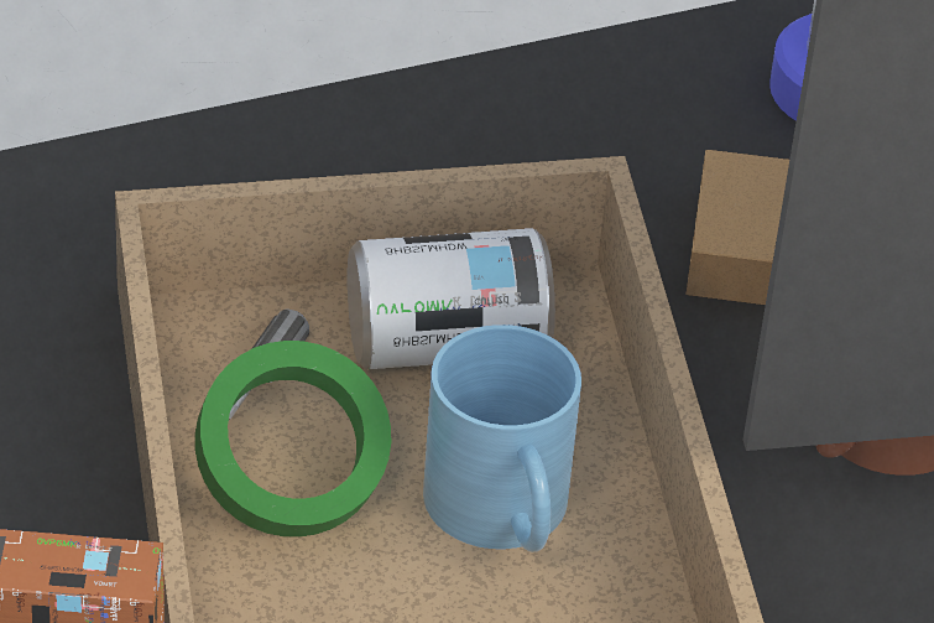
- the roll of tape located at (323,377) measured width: 0.3 ft
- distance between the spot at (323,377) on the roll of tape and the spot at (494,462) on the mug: 0.4 ft
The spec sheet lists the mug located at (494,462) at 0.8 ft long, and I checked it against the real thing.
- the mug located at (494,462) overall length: 0.8 ft
